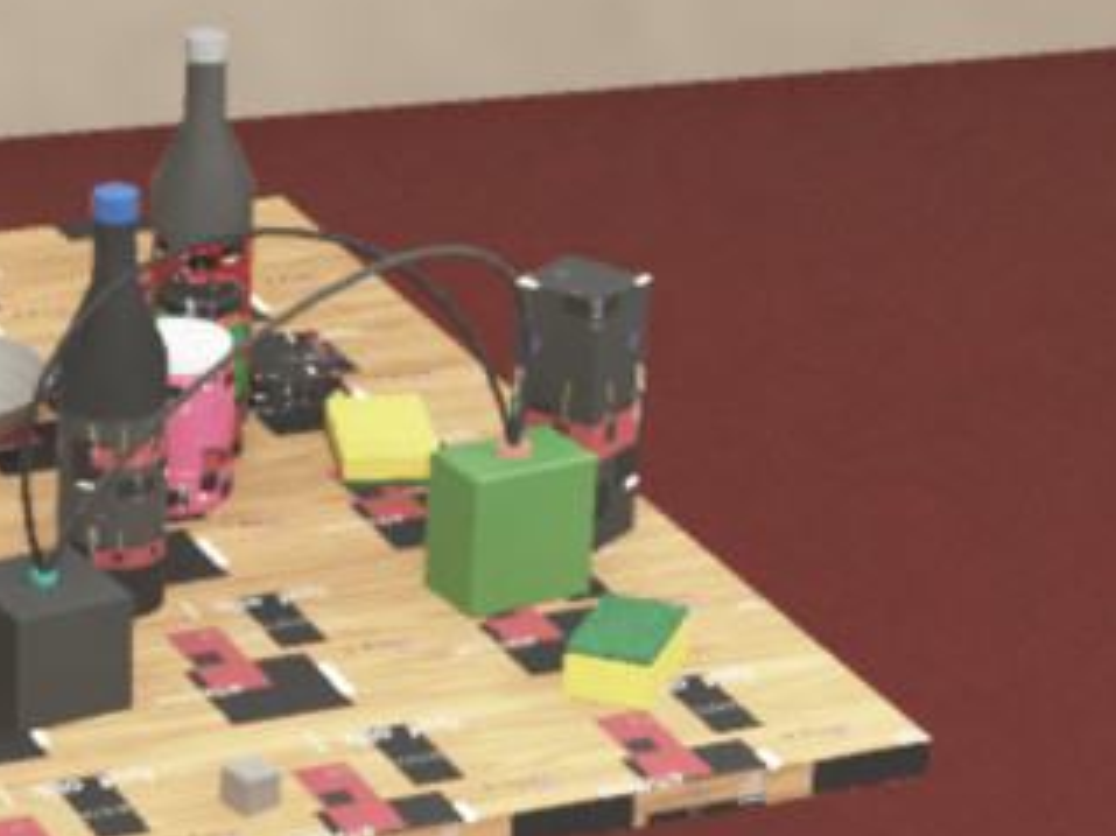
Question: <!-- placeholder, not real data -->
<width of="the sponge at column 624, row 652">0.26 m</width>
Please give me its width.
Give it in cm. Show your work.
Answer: Depth ≈ 324.6 cm
Edge pixels: (567, 640), (681, 661)
Size in the image = √((681 - 567)² + (661 - 640)²) = 116 px
Focal length ≈ 4860 px
Actual size = depth × size in the image / focal length = 324.6 × 116 / 4860 = 7.7 cm
